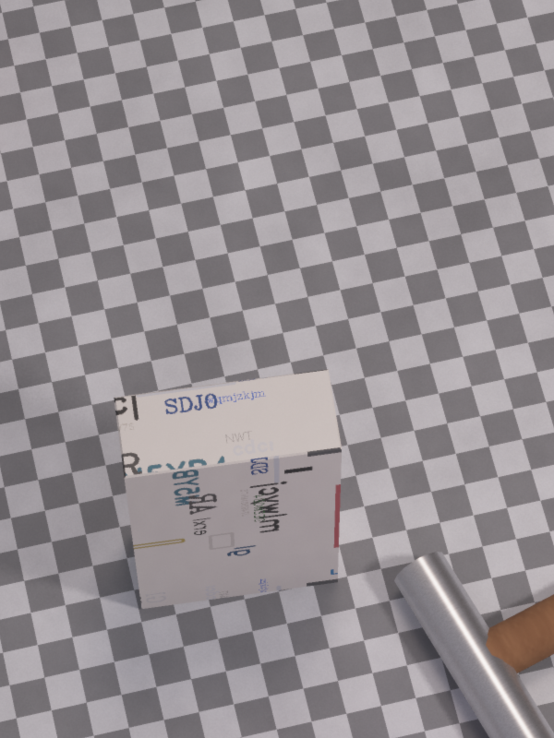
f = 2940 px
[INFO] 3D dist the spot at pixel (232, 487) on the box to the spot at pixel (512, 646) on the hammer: 17 cm.
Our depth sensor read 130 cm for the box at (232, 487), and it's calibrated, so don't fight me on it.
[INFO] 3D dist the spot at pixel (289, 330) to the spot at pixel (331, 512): 16 cm.
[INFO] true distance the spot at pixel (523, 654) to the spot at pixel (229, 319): 24 cm.
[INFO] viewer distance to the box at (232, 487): 130 cm.
